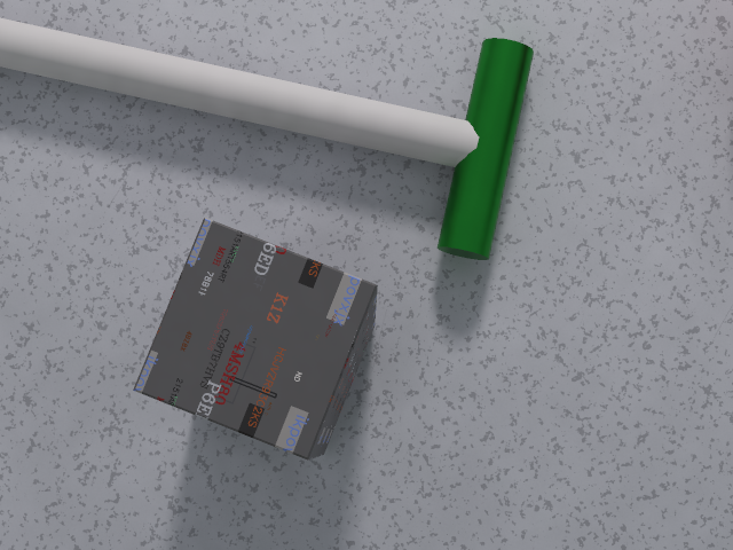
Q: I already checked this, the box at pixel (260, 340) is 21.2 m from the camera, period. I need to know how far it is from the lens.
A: About 21.2 in, going by the photo. Is 21.2 m a typo?
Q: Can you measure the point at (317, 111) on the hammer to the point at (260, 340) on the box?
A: It comes to 8.5 in.
